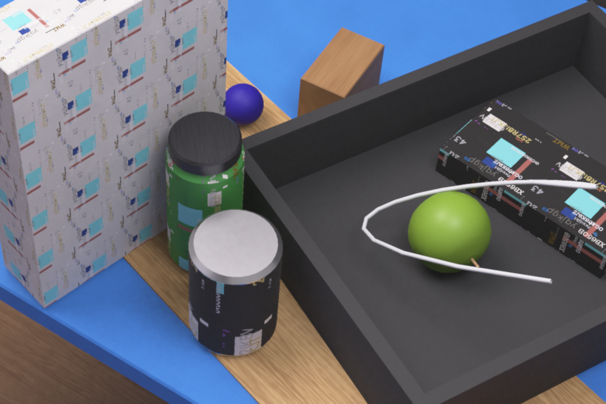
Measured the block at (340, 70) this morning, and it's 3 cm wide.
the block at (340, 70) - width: 3 cm.
